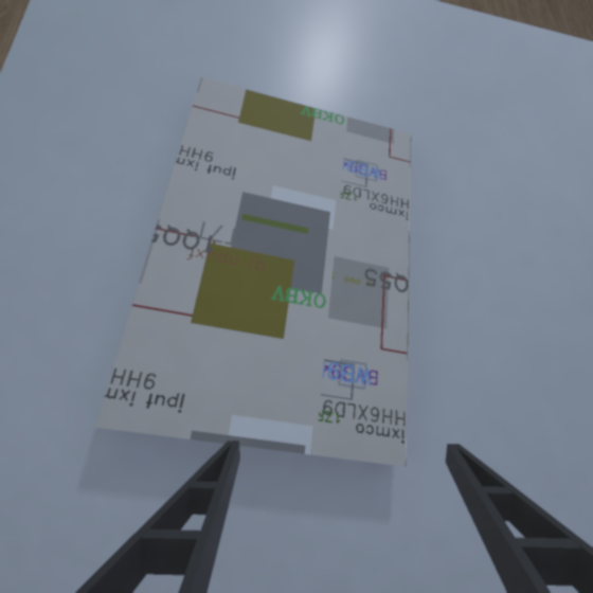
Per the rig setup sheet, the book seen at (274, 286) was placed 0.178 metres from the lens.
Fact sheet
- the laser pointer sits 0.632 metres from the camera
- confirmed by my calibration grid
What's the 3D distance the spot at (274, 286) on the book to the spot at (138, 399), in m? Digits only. 0.077
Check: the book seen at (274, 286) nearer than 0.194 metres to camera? yes
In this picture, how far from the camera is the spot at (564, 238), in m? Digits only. 0.247
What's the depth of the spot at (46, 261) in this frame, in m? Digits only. 0.173
